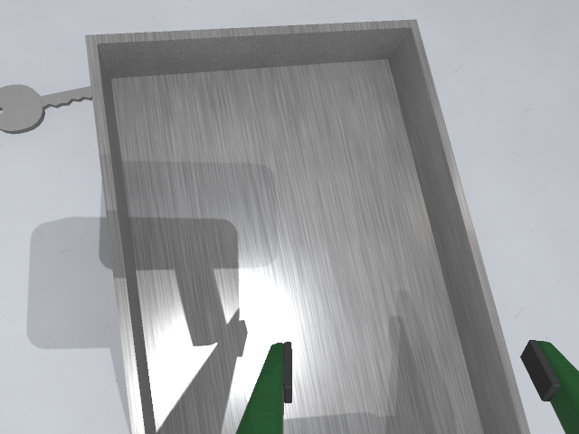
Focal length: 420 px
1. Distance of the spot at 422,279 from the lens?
Roughly 230 millimetres.
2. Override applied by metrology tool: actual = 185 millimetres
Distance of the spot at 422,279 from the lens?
185 millimetres.
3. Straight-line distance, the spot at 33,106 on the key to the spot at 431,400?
Roughly 201 millimetres.
